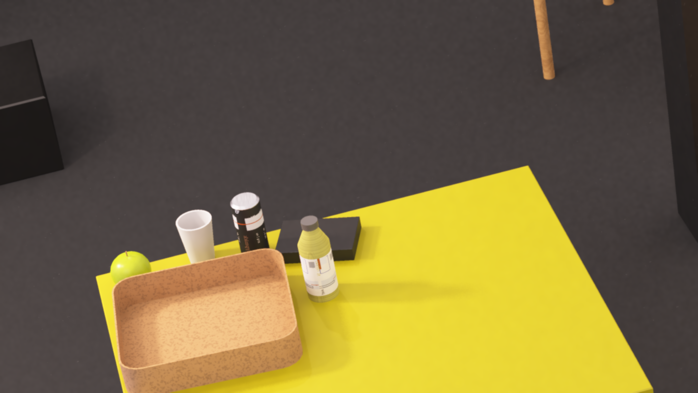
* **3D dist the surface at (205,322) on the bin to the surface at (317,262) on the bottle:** 0.23 m
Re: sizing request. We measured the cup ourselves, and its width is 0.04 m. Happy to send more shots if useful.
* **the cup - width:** 0.04 m
